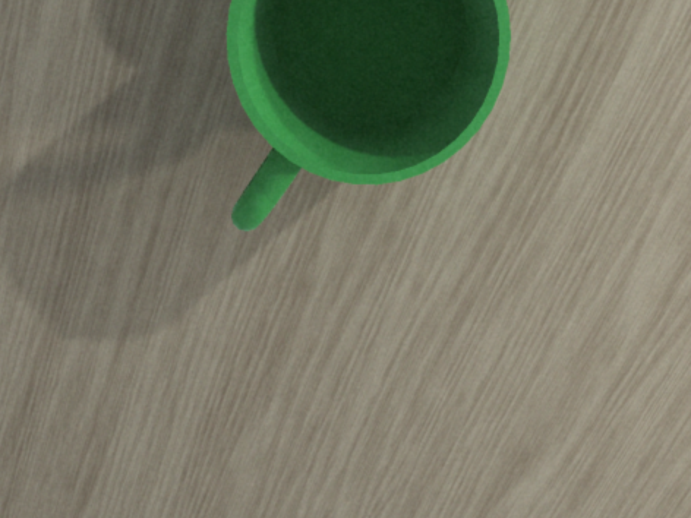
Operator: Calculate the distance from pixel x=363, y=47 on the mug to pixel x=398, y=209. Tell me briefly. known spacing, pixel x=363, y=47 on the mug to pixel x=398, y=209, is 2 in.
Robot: 2 in
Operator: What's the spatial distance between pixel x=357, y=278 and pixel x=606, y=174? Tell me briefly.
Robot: I get 3.3 in.
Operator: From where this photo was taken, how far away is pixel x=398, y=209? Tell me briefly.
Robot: The depth is 9.2 in.
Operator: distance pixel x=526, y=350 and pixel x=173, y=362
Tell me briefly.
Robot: Straight line: 4.7 in.
